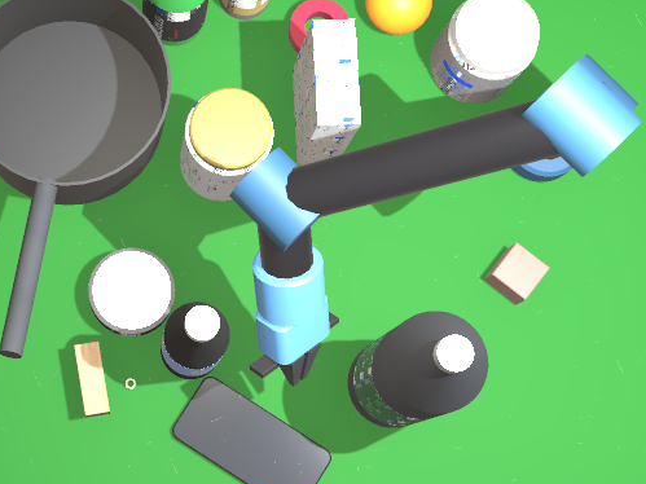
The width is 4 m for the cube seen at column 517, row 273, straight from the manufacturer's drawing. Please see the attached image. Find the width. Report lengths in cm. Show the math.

4 m can't be right, so I'll go by the picture.
Depth ≈ 161.3 cm
Endpoints: (498, 259), (534, 287)
Apparent size = √((534 - 498)² + (287 - 259)²) = 46 px
Focal length ≈ 1650 px
Real size = depth × apparent size / focal length = 161.3 × 46 / 1650 = 4.5 cm
